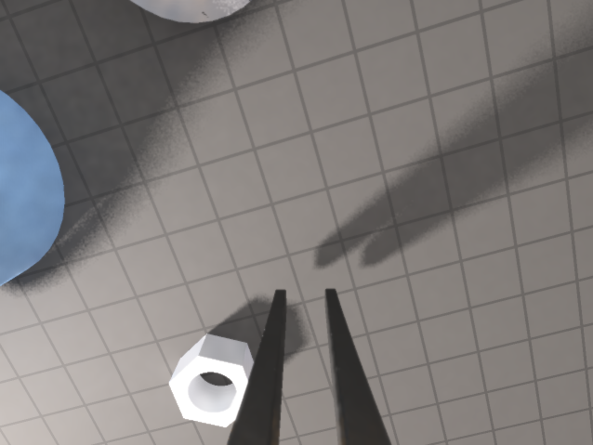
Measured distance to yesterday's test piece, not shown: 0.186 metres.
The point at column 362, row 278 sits 0.136 metres from the camera.
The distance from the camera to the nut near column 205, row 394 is 0.143 metres.
